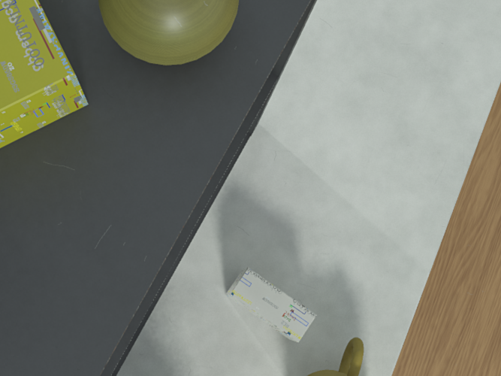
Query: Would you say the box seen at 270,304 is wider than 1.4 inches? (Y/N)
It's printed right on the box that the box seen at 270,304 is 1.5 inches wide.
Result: Y.
